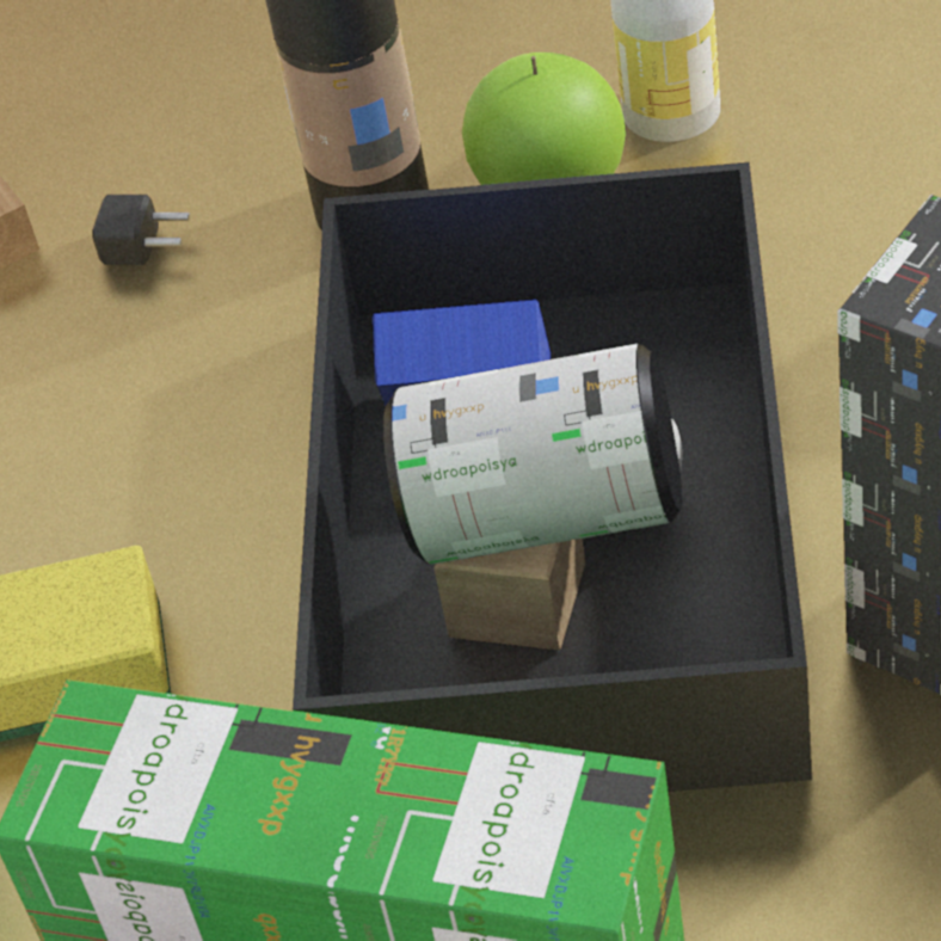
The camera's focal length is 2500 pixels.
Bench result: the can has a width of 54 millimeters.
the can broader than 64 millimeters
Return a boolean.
false
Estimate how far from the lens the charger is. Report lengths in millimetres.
Depth: 921 millimeters.
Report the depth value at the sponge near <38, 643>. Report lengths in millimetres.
The depth is 776 millimeters.
